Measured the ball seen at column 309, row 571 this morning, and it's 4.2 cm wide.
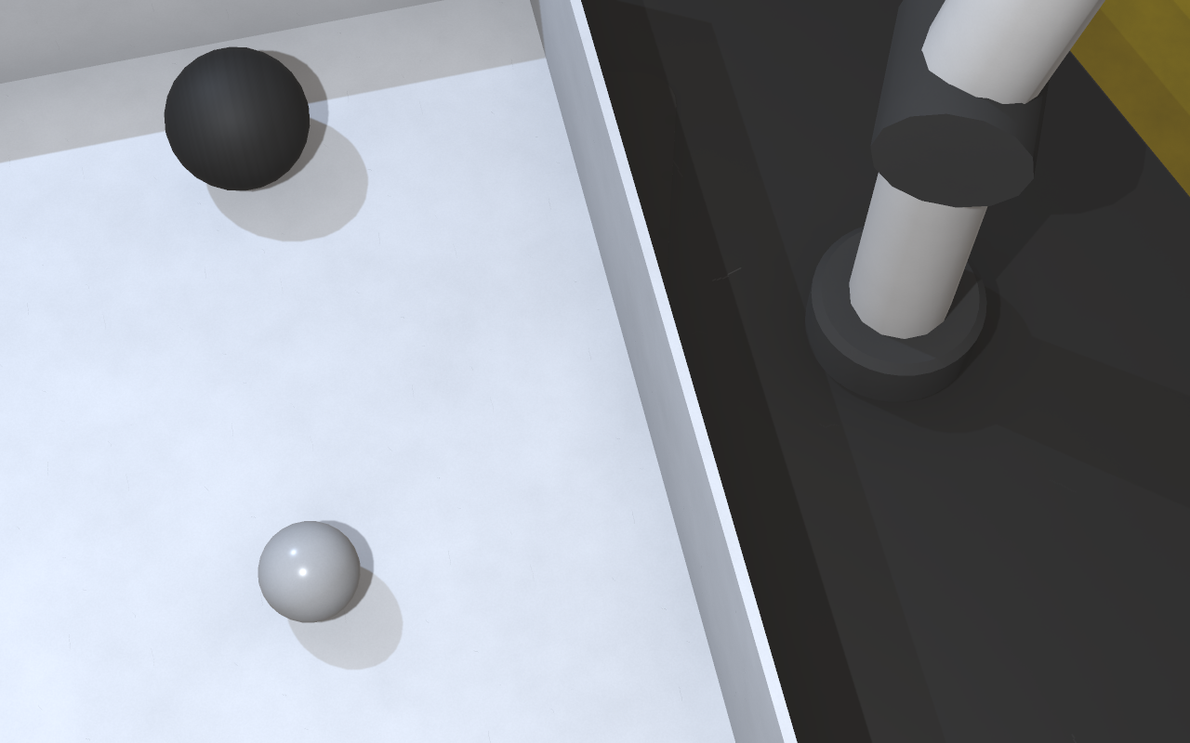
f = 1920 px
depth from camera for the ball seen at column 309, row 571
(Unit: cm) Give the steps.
Physical size = 4.2 cm, as given
Edges: (257, 571), (360, 571)
Size in the image = 360 - 257 = 103 px
Distance = focal length * physical size / size in the image = 1920 * 4.2 / 103 = 78.3 cm
